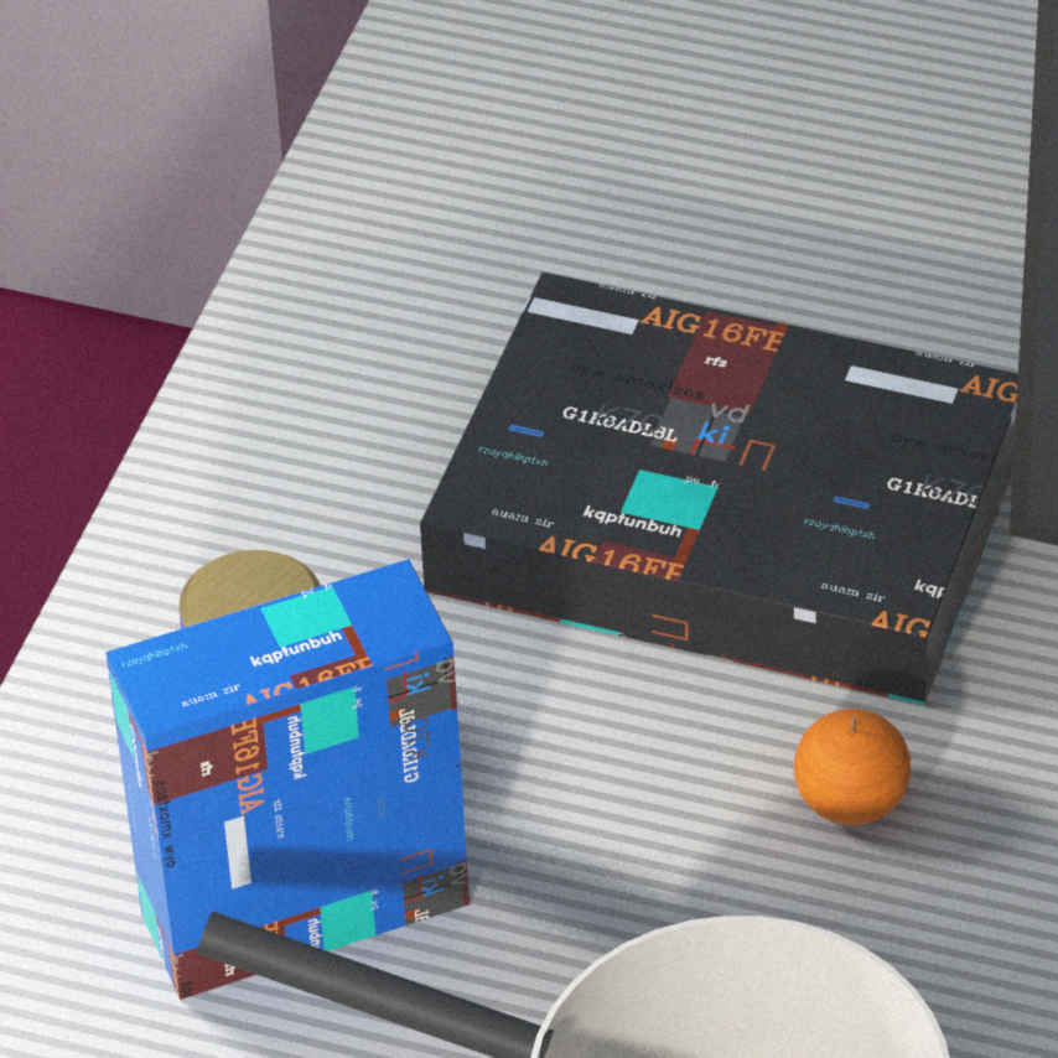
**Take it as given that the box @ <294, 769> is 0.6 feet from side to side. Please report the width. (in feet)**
0.6 feet

